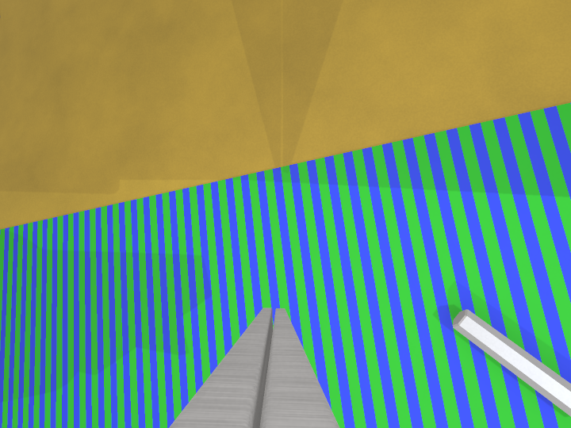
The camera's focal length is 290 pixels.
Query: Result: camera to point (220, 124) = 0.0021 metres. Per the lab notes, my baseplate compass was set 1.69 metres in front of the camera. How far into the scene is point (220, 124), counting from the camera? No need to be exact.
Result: 0.0021 metres can't be right. It looks like about 0.16 metres.
